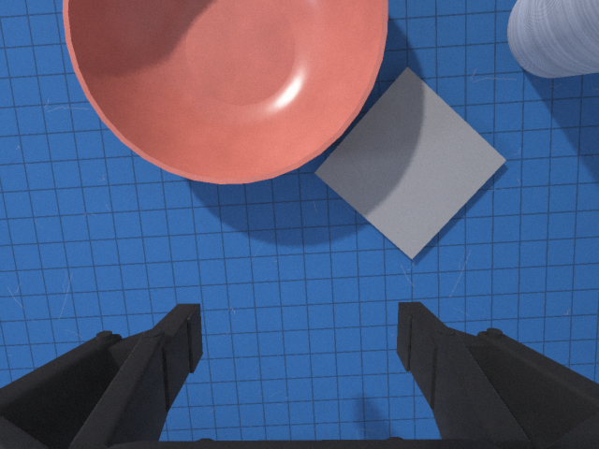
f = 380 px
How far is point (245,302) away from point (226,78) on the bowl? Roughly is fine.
16cm.
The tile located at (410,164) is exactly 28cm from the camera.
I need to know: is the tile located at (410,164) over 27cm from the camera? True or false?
True.
